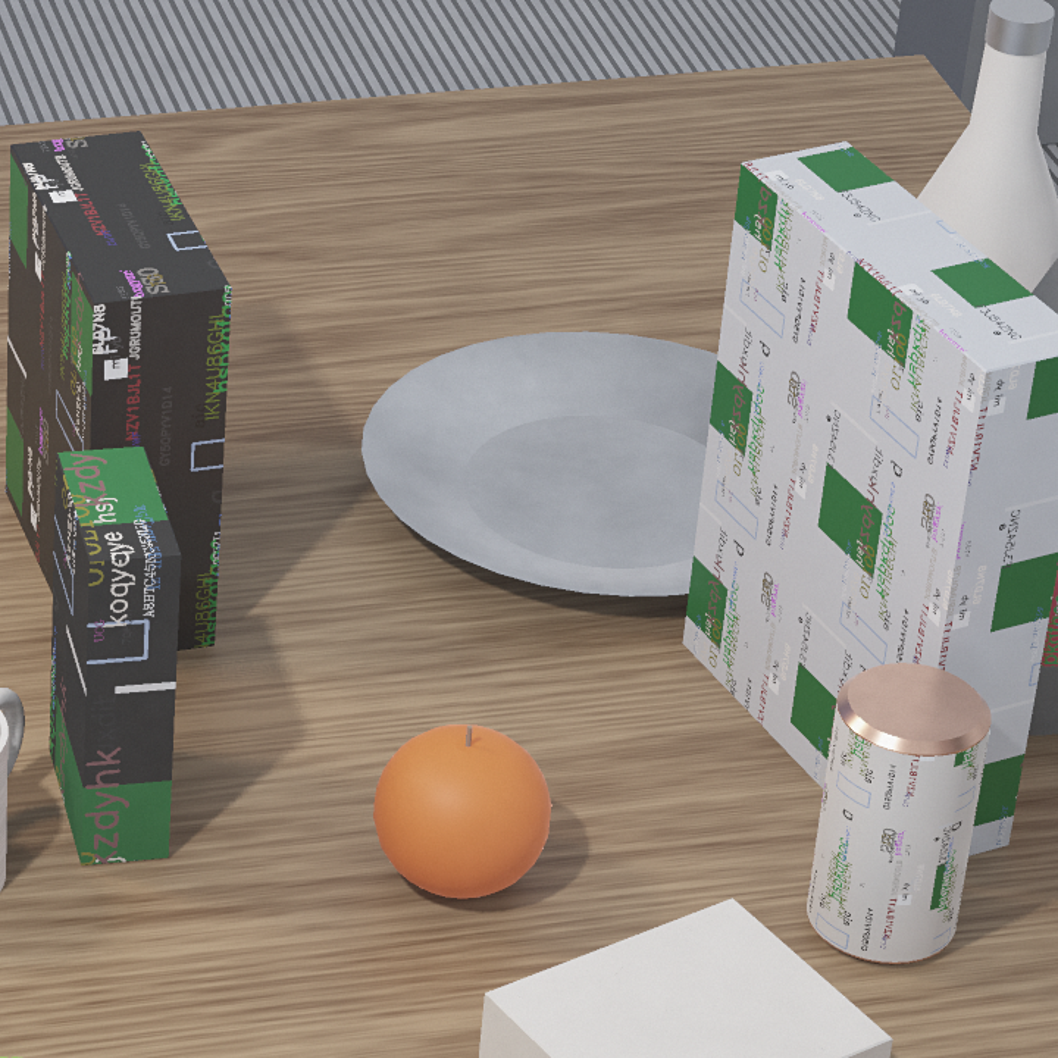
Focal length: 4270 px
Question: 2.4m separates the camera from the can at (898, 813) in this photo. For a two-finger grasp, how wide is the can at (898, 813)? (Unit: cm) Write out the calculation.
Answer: Depth = 240.0 cm, as given
Edges: (822, 802), (973, 825)
Apparent size = √((973 - 822)² + (825 - 802)²) = 153 px
True size = depth × apparent size / focal length = 240.0 × 153 / 4270 = 8.6 cm
